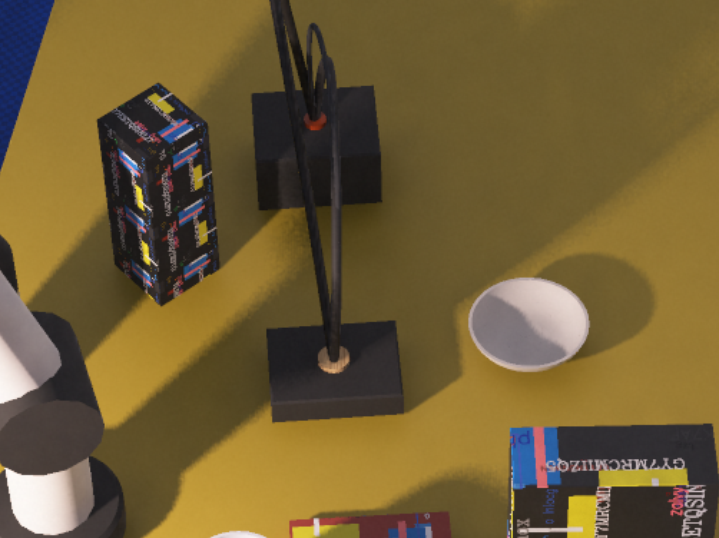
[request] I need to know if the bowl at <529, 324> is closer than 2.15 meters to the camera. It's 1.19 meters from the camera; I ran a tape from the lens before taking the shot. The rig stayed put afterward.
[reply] yes
